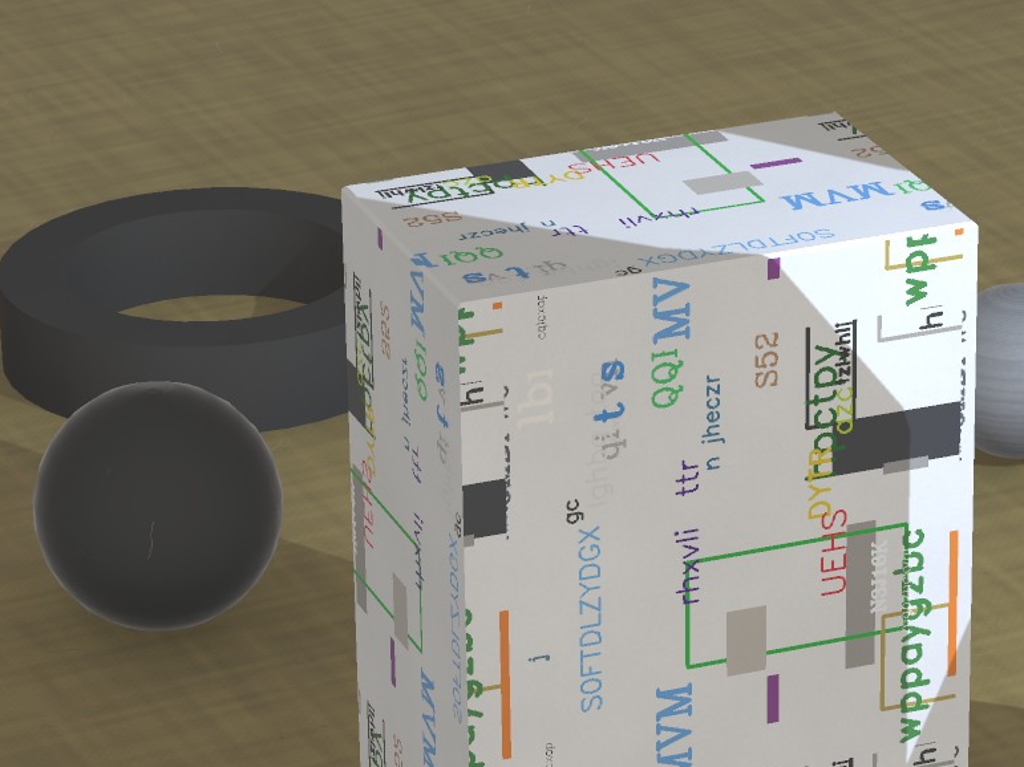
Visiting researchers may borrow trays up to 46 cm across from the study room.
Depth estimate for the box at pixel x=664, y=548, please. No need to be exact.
103 cm
